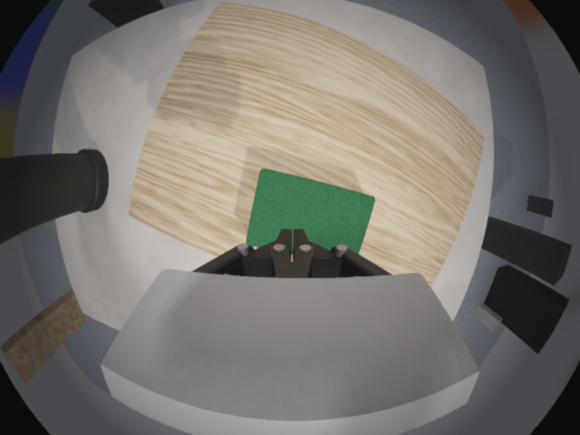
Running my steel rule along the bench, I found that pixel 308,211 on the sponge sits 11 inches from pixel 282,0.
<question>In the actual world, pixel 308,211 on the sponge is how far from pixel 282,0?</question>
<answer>11 inches</answer>
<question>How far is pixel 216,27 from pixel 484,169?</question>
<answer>It comes to 17.2 inches.</answer>
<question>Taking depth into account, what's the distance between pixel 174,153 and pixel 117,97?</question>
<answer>I get 5.7 inches.</answer>
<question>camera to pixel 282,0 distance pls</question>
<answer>5.9 inches from the camera.</answer>
